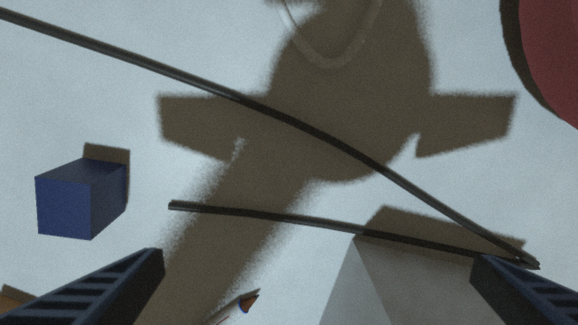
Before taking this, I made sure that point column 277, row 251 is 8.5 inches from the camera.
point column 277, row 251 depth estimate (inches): 8.5
